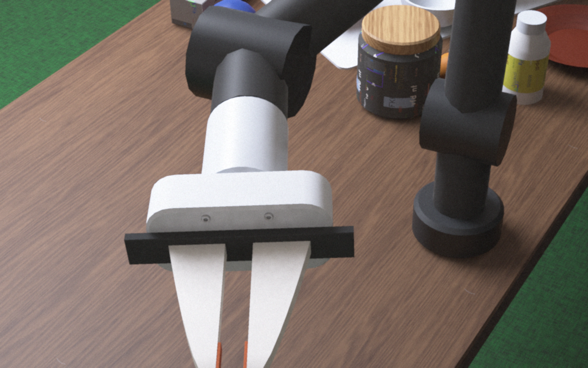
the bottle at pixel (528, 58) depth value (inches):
44.5
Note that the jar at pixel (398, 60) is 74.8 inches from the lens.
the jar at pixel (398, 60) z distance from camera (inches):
74.8
